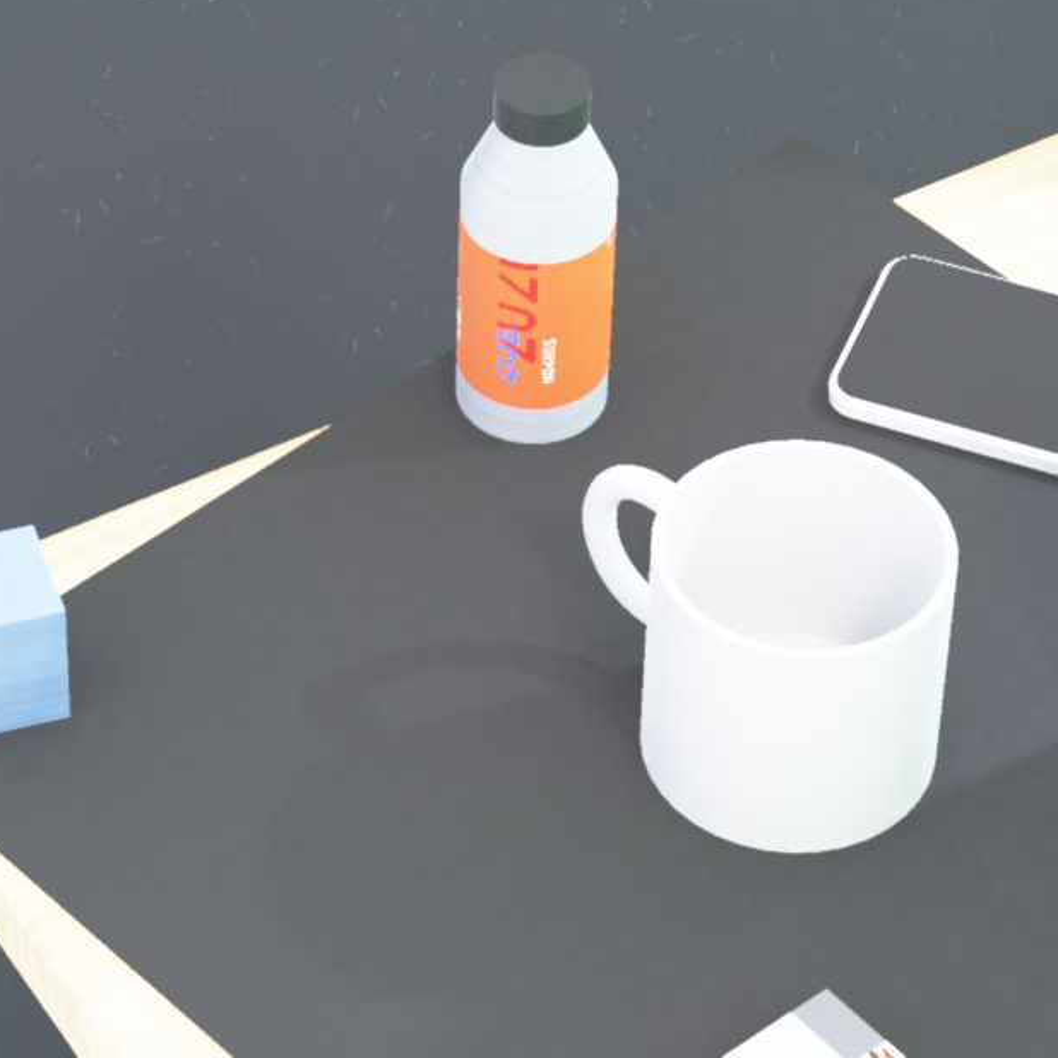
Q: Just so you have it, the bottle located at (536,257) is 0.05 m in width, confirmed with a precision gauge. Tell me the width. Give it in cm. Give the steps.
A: Physical span = 5.0 cm (your figure)
Answer: 5.0 cm
